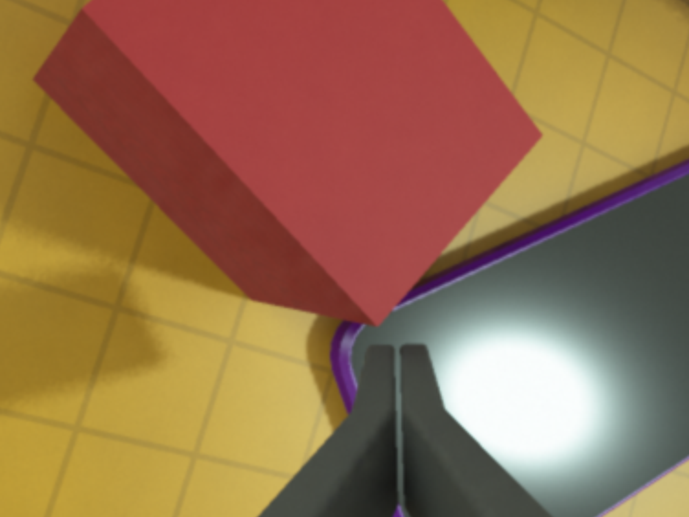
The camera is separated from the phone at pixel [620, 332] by 21.8 cm.
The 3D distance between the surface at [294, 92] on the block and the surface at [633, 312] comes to 12.8 cm.
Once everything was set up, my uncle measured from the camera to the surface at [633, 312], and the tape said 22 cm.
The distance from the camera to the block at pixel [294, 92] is 12.7 cm.
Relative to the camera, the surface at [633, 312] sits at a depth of 22 cm.
